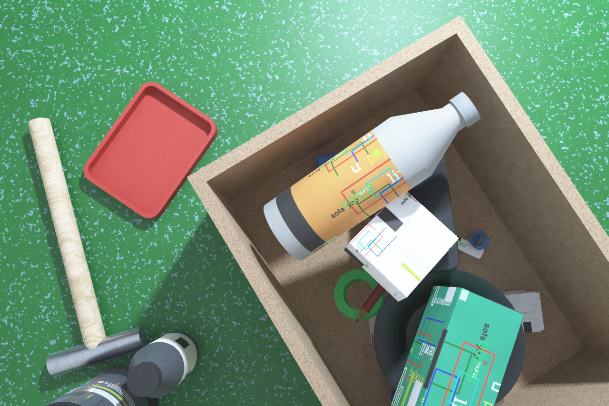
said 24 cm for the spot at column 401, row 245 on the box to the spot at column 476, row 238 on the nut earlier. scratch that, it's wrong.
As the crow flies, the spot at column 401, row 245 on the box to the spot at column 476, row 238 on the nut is 18 cm.
